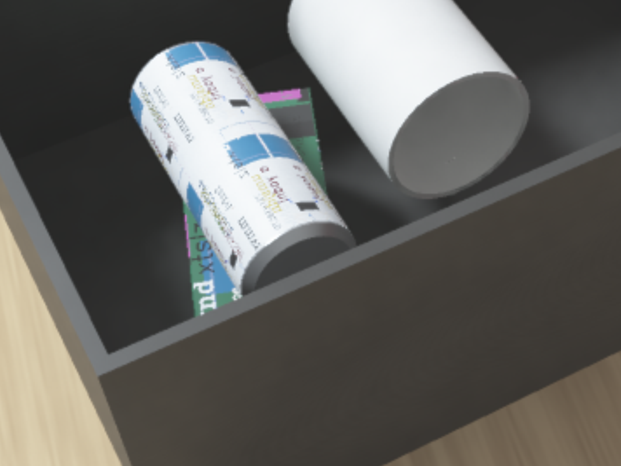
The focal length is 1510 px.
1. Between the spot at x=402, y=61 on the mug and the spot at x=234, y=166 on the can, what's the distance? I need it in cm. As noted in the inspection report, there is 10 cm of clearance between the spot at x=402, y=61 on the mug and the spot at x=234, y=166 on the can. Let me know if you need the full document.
10 centimeters
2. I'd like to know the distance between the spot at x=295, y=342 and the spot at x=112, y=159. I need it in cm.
~25.1 centimeters
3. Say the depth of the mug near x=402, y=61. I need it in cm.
~66.3 centimeters
